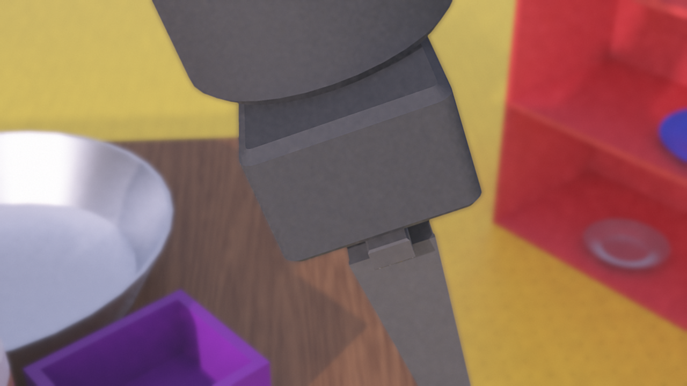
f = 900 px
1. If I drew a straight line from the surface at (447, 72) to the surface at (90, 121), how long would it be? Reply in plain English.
Measured point to point, the surface at (447, 72) and the surface at (90, 121) are 0.907m apart.
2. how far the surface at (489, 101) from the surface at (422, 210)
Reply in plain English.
From the surface at (489, 101) to the surface at (422, 210) it is 2.041m.
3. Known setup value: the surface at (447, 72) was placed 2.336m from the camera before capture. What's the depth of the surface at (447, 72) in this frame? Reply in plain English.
Seen from the camera, the surface at (447, 72) lies at a depth of 2.336m.
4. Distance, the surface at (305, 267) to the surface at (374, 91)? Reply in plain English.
A string stretched from the surface at (305, 267) to the surface at (374, 91) would measure 0.387m.
